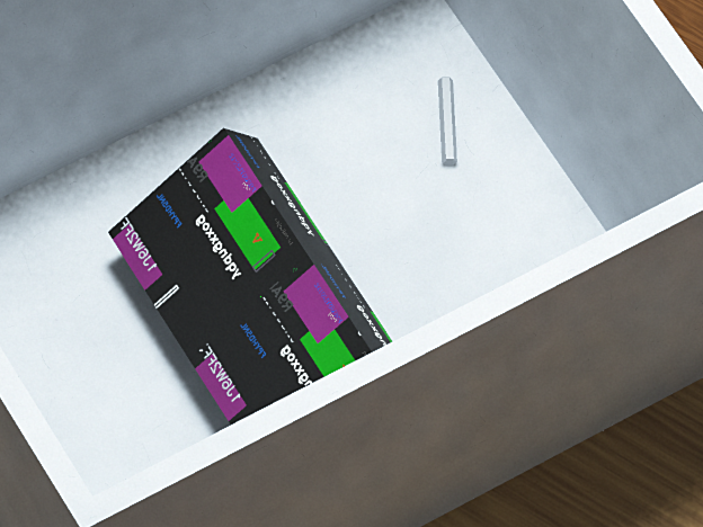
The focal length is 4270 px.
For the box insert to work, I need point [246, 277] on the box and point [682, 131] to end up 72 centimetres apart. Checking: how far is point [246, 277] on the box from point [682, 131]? It comes to 25 centimetres.
